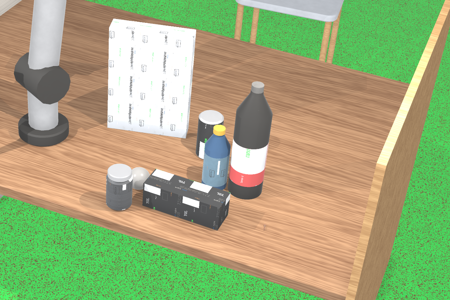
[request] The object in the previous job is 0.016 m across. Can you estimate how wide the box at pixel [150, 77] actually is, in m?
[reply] 0.22 m
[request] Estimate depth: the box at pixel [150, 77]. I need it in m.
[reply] 2.37 m
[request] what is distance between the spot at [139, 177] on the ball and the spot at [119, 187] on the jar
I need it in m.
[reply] 0.1 m
